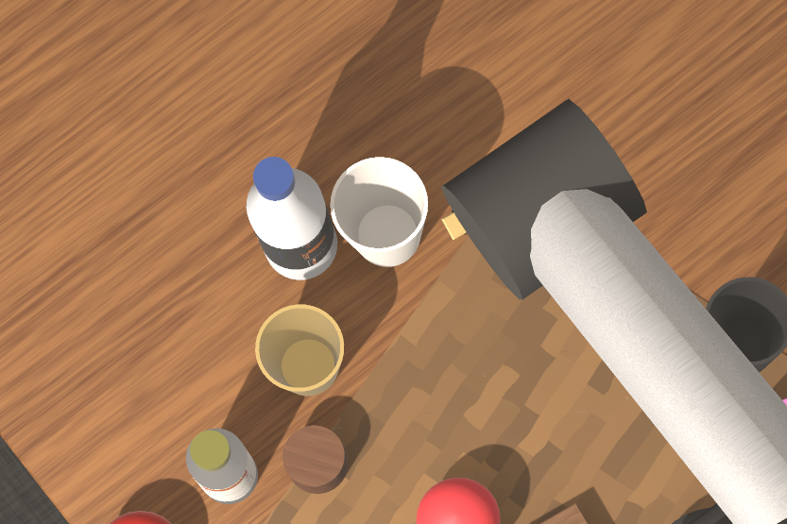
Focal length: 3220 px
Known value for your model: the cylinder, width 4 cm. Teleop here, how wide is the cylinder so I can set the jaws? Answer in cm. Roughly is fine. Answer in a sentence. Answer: The cylinder has a width of 4 cm.
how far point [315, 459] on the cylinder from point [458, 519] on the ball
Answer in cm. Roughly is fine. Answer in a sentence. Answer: Point [315, 459] on the cylinder and point [458, 519] on the ball are 11 cm apart.
